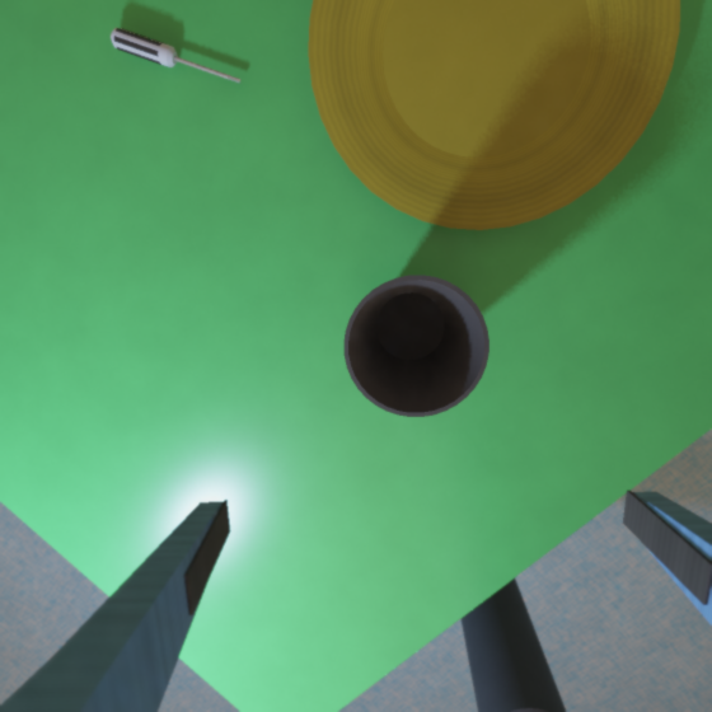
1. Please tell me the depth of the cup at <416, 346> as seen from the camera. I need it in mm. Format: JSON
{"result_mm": 383}
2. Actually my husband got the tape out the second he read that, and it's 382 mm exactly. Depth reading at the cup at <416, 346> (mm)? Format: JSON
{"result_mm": 382}
